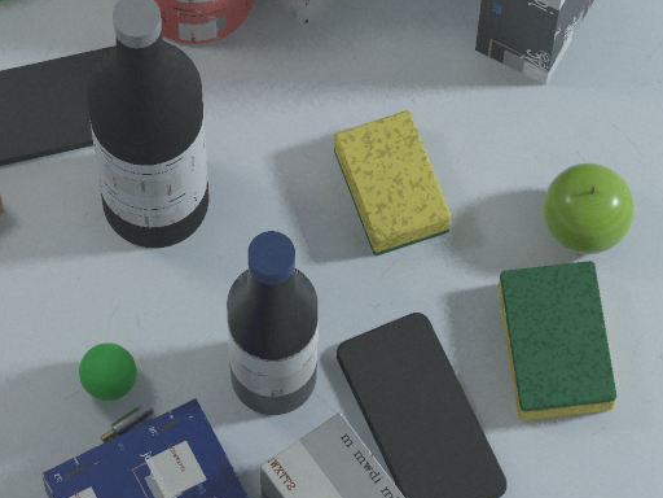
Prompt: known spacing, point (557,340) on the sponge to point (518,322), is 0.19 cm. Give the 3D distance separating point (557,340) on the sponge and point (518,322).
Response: It looks closer to 3 cm, so I'd double-check that 0.19 cm.

